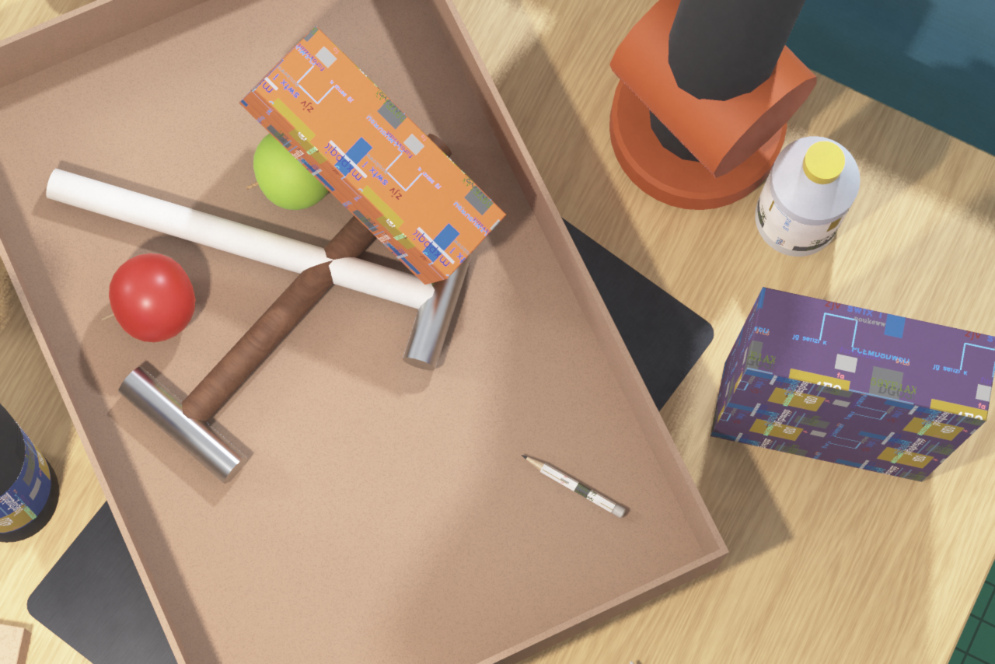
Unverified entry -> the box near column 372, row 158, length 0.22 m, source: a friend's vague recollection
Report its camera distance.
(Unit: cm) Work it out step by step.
True size ≈ 20.2 cm
Edges: (276, 63), (470, 253)
Size in the image = √((470 - 276)² + (253 - 63)²) = 272 px
Focal length ≈ 2260 px
Depth = focal length × true size / size in the image = 2260 × 20.2 / 272 = 167.8 cm
